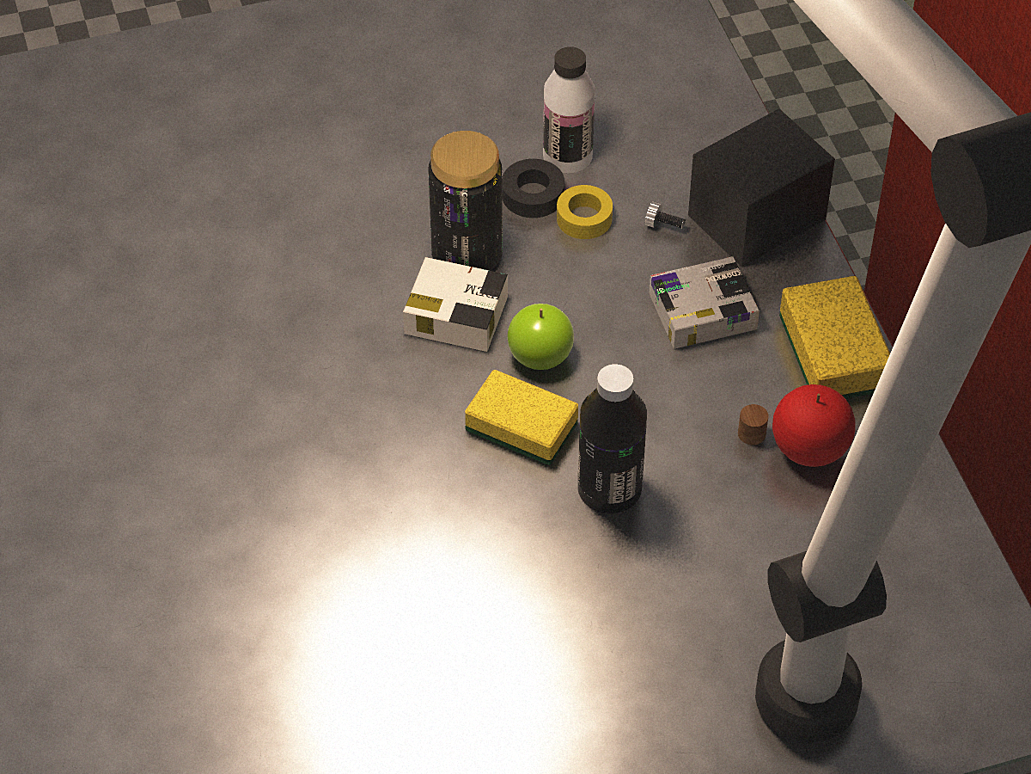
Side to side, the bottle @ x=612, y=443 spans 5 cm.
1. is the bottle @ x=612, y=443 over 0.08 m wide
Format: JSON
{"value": false}
